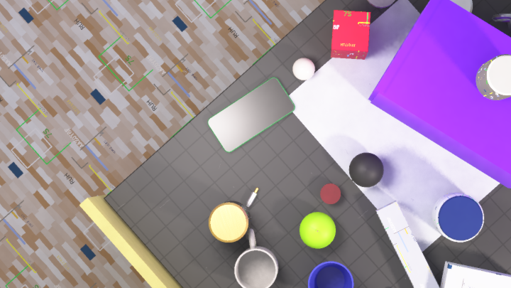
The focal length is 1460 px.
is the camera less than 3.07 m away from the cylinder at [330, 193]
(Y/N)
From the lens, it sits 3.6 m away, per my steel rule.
N.
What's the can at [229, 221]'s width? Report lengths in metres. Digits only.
0.1
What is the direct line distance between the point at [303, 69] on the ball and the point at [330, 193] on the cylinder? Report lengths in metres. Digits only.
0.31
